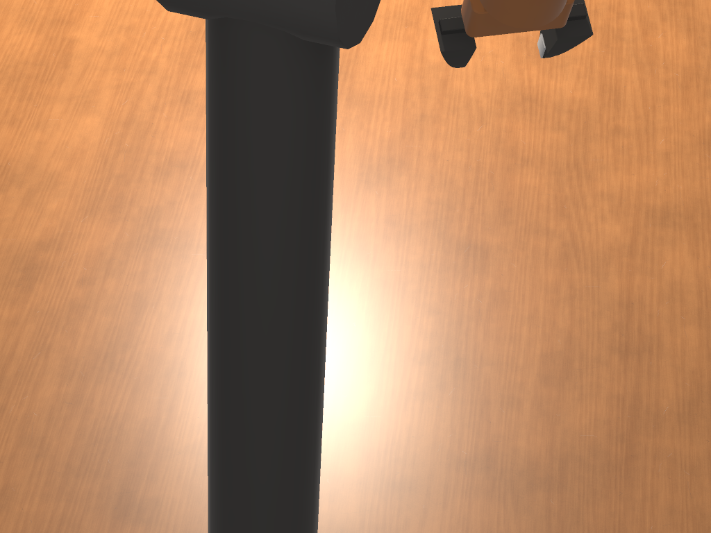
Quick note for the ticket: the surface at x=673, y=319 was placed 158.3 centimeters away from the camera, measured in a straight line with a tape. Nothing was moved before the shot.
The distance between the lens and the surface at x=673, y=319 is 158.3 centimeters.
